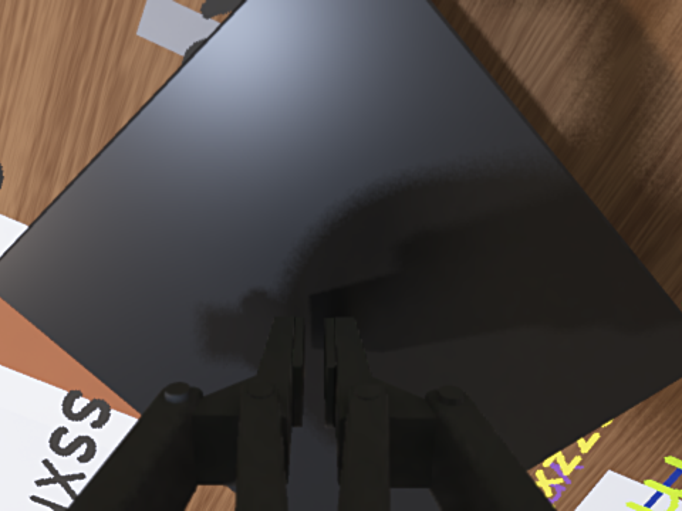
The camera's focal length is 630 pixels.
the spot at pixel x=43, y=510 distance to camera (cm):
23.3
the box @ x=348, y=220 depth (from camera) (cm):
14.8
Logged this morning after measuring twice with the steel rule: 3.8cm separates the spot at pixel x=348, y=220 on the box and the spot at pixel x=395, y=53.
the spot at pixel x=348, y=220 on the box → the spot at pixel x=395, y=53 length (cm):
3.8
